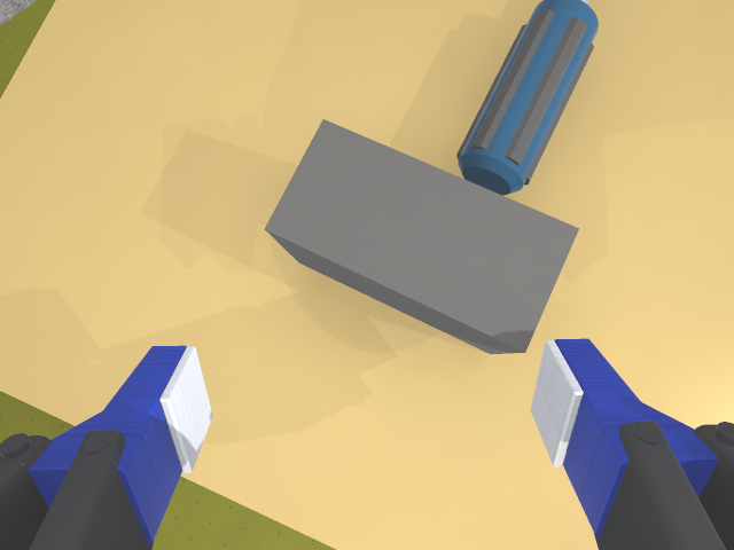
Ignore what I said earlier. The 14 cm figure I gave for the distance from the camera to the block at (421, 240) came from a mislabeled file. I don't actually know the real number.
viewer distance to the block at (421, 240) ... 13 cm.
